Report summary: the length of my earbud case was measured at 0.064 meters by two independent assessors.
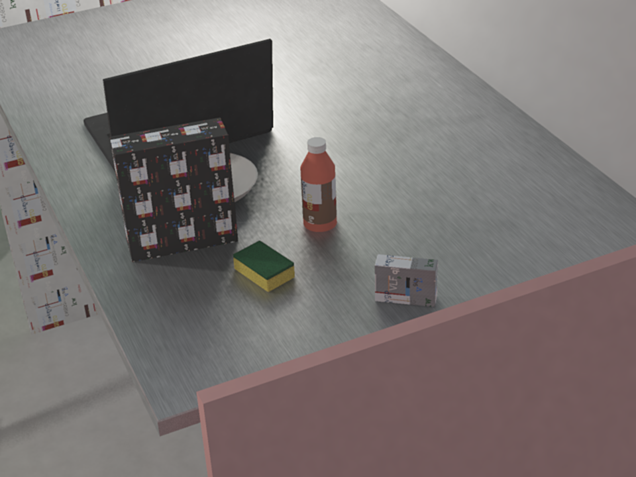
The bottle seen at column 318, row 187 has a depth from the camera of 1.83 meters.
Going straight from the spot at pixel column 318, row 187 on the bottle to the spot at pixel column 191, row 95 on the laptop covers 0.34 meters.
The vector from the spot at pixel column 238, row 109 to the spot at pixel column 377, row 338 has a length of 0.94 meters.
